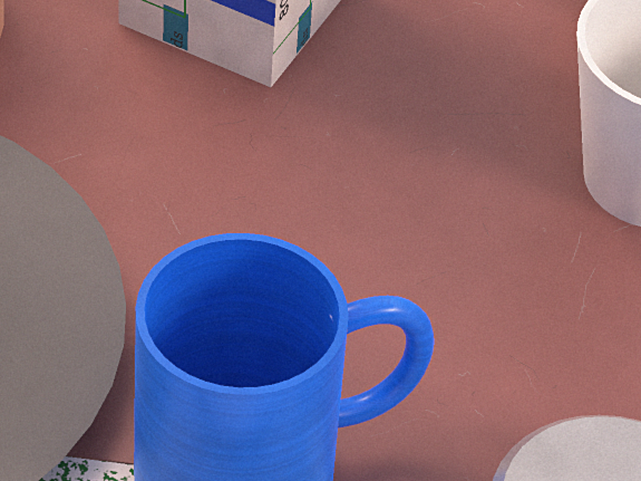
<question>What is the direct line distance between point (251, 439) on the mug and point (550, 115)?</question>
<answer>263 millimeters.</answer>
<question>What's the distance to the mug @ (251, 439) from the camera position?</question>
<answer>961 millimeters.</answer>
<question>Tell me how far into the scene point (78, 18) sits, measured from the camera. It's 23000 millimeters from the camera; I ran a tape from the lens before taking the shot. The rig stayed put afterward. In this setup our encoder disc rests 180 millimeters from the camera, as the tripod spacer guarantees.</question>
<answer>Roughly 1189 millimeters. The 23000 millimeters figure must have the wrong number or unit.</answer>
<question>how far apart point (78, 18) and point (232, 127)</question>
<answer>89 millimeters.</answer>
